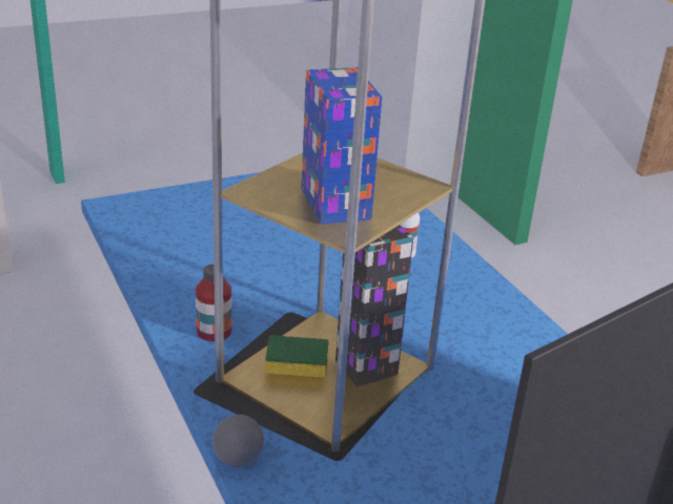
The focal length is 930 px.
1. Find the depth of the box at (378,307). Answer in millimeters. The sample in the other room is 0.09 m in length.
1299 millimeters.
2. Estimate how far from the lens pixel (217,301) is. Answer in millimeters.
1285 millimeters.
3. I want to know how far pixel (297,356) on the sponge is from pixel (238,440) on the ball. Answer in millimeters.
218 millimeters.
